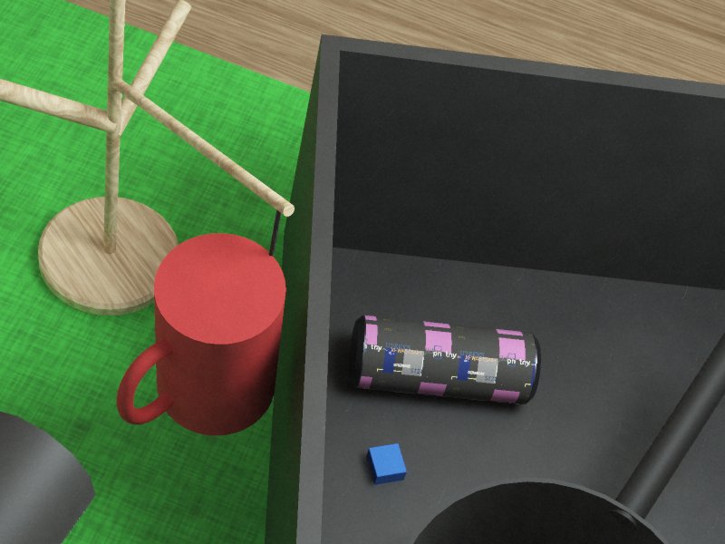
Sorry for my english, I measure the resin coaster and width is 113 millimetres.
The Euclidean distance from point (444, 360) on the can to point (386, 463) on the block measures 84 millimetres.
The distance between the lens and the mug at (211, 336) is 841 millimetres.
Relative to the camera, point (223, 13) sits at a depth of 2318 millimetres.
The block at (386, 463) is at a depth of 1044 millimetres.
